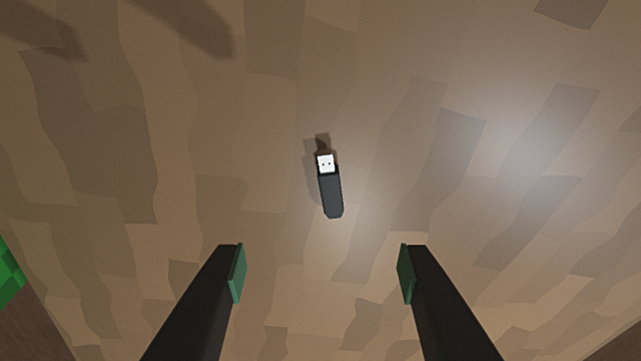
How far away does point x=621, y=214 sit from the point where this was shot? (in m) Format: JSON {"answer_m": 0.21}
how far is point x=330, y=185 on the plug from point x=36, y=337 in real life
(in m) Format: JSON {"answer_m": 2.307}
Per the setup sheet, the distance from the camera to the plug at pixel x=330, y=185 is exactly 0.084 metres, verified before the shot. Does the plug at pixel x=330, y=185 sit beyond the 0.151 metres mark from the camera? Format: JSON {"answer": false}
